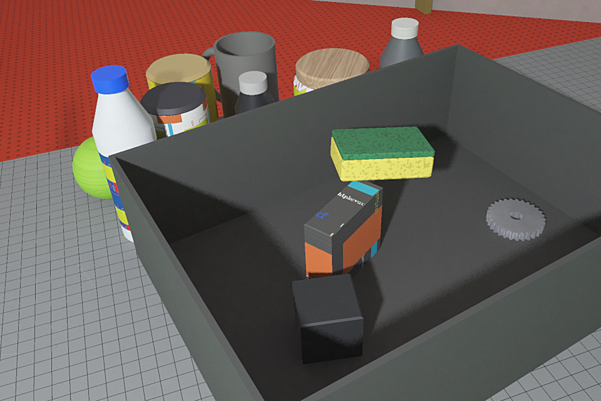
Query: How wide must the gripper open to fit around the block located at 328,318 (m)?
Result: 0.051
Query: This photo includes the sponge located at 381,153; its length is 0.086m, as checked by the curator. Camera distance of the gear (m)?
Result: 0.524
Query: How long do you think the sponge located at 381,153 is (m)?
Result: 0.086
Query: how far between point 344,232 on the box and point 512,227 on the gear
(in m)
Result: 0.174
